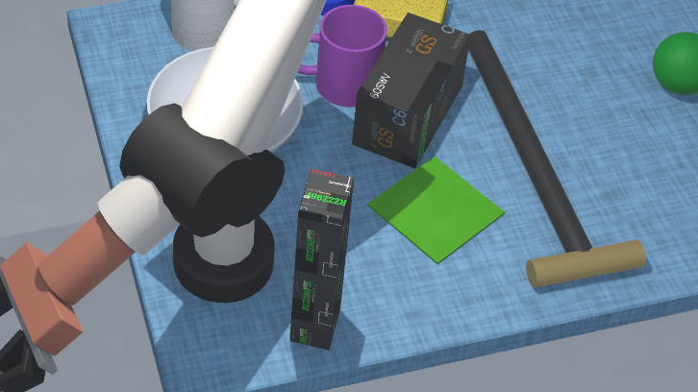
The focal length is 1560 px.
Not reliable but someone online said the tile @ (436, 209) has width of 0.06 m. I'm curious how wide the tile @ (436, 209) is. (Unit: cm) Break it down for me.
Depth: about 154.3 cm
Edges: (402, 179), (471, 238)
Apparent size = sqrt((471 - 402)^2 + (238 - 179)^2) = 91 px
True size = depth * apparent size / focal length = 154.3 * 91 / 1560 = 9.0 cm
